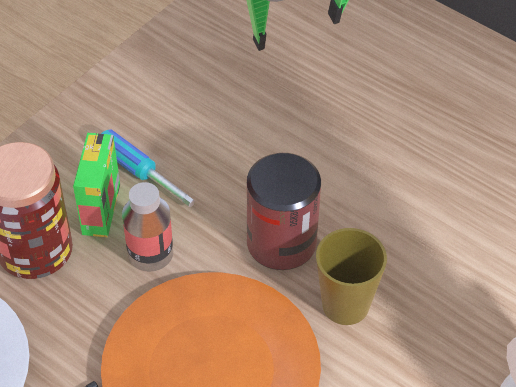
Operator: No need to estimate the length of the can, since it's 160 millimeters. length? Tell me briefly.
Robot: 160 millimeters.
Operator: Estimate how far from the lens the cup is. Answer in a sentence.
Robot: The depth is 1548 millimeters.
